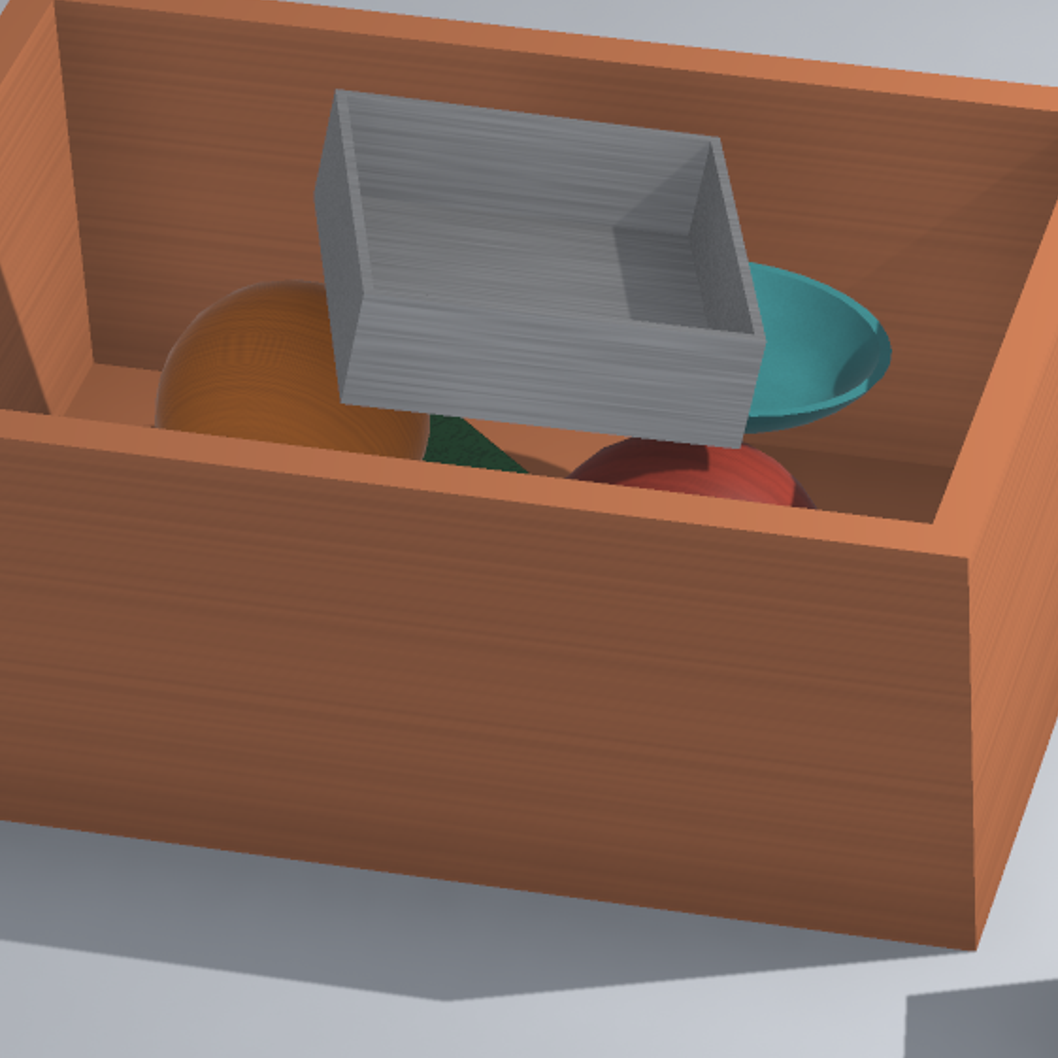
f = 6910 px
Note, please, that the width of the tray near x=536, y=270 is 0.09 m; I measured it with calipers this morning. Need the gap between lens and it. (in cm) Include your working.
Real size ≈ 9.0 cm (your figure)
Edges: (321, 244), (755, 295)
Size in pixels = sqrt((755 - 321)^2 + (295 - 244)^2) = 437 px
Depth = focal length * real size / size in pixels = 6910 * 9.0 / 437 = 142.3 cm
